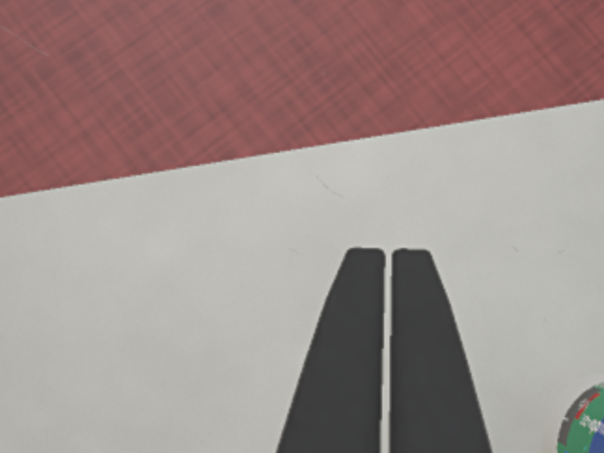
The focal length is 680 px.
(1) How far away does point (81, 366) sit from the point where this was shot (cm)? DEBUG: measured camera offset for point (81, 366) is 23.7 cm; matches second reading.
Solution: 23.7 cm
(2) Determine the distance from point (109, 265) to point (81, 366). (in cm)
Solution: Roughly 3.4 cm
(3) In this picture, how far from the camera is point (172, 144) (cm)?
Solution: Roughly 24.5 cm
